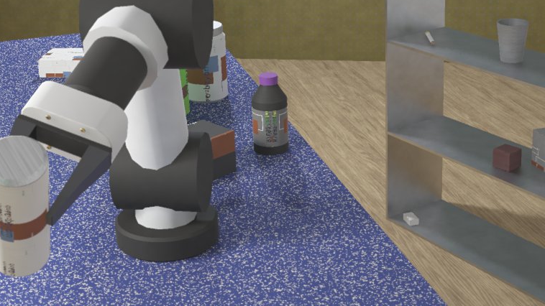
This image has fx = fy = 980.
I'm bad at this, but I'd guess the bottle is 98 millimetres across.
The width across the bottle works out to 56 millimetres.
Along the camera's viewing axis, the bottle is 1569 millimetres out.
